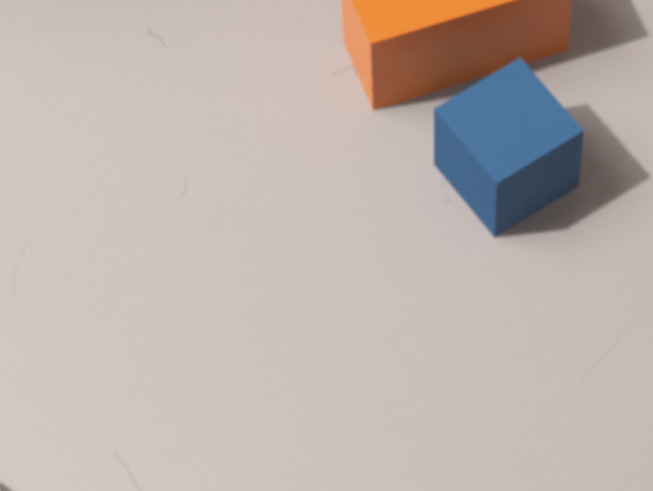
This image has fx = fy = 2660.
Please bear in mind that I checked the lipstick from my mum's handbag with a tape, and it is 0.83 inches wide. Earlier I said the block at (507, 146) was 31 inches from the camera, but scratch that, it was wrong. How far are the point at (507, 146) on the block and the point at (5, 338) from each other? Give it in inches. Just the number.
4.8
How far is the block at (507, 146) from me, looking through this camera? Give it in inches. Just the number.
23.4
